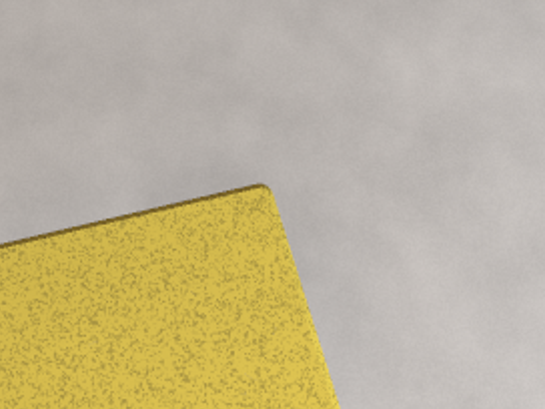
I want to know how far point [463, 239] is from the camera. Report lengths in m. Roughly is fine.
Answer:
That's 0.22 metres.
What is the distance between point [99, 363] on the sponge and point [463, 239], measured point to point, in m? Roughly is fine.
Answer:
About 0.12 metres apart.
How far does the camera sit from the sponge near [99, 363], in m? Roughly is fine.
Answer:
Estimated at 0.16 metres.
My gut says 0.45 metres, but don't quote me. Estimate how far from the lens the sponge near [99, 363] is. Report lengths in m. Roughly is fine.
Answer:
About 0.16 metres.
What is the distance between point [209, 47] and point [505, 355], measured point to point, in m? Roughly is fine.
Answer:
It's about 0.13 metres.
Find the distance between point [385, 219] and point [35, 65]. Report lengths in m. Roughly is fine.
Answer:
Looks like 0.12 metres.
